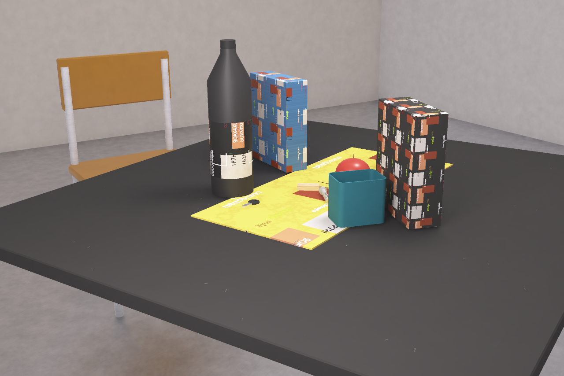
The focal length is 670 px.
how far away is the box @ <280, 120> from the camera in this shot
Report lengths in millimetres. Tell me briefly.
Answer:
Looks like 1509 mm.
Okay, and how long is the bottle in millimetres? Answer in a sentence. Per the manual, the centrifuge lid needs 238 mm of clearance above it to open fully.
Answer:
It measures roughly 314 mm.
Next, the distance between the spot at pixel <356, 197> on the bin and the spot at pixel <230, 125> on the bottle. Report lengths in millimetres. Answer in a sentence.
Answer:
I'd say 300 mm.
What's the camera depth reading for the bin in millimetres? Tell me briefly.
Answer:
1196 mm or so.
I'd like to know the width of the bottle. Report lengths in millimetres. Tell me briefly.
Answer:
Looks like 86 mm.
